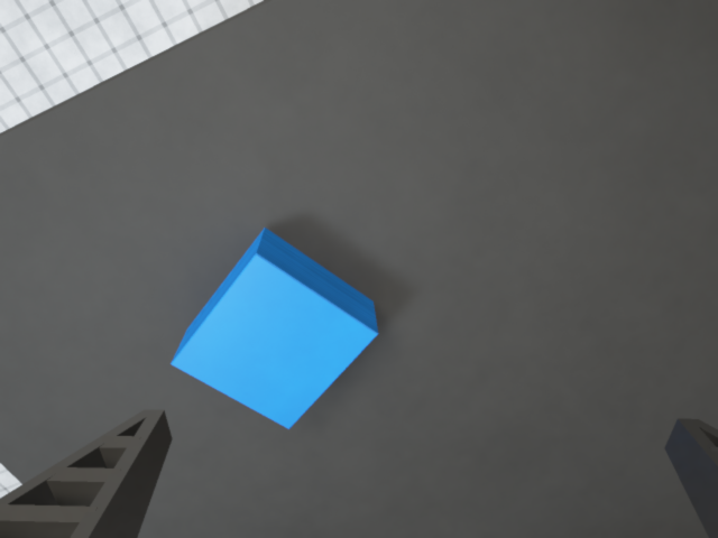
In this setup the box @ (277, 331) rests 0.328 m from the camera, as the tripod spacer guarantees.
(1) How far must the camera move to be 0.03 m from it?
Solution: 0.298 m.
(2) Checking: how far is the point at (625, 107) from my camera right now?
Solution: About 0.323 m.
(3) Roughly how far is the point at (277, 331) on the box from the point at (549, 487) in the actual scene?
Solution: About 0.312 m.
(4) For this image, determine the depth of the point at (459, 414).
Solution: About 0.425 m.
